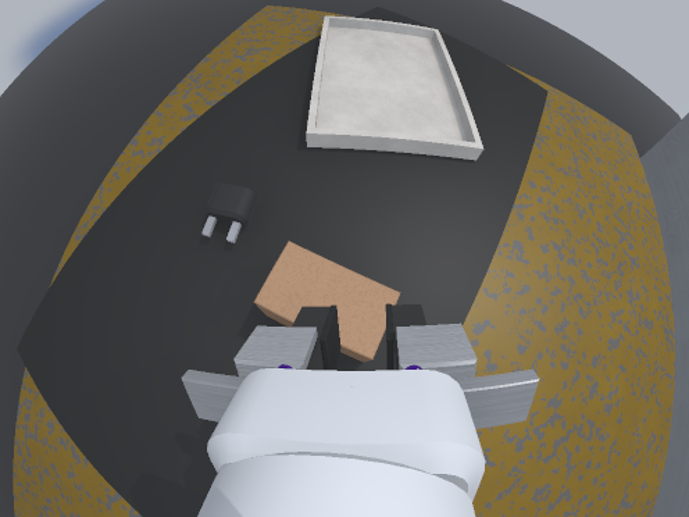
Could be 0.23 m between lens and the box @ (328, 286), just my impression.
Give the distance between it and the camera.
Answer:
0.183 m
